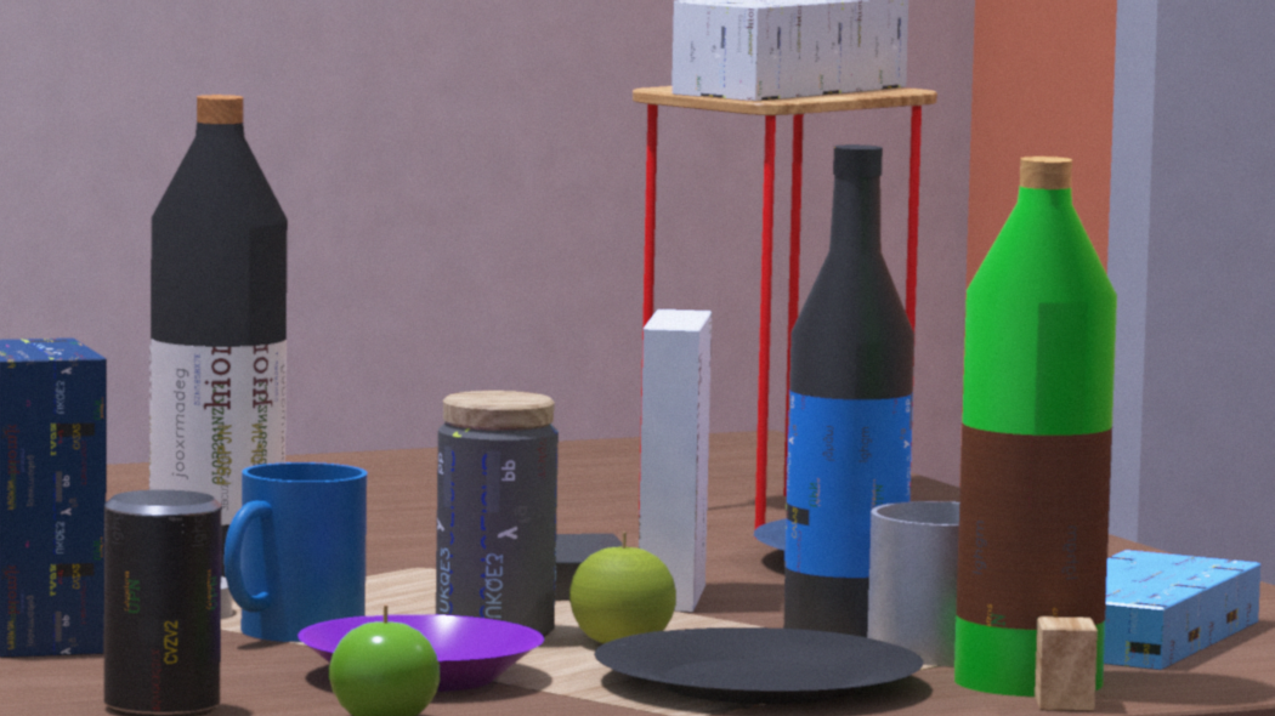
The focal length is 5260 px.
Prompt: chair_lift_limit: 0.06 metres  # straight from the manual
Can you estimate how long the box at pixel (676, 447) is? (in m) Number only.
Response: 0.17

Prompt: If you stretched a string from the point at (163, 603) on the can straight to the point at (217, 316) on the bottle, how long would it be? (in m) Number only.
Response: 0.44

